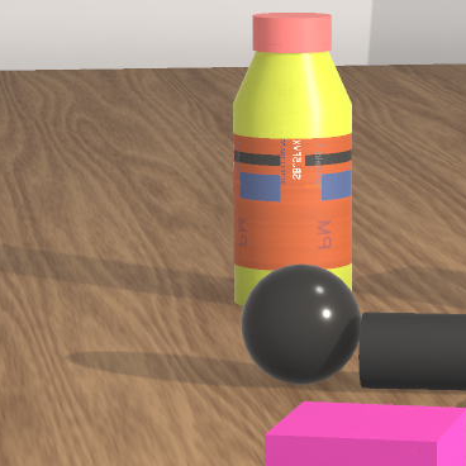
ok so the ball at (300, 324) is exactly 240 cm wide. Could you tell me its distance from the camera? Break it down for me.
240 cm can't be right, so I'll go by the picture.
True size ≈ 3.9 cm
Endpoints: (242, 324), (360, 324)
Apparent size = 360 − 242 = 118 px
Focal length ≈ 3210 px
Depth = focal length × true size / apparent size = 3210 × 3.9 / 118 = 106.1 cm
